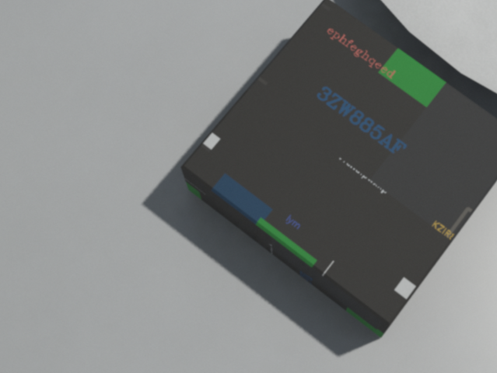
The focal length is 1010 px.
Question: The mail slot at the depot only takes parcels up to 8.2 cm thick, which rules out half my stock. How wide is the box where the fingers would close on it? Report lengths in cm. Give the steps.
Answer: Distance from the camera ≈ 30.1 cm
Endpoints: (250, 86), (454, 239)
Size in the image = √((454 - 250)² + (239 - 86)²) = 255 px
Actual size = distance from the camera × size in the image / focal length = 30.1 × 255 / 1010 = 7.6 cm
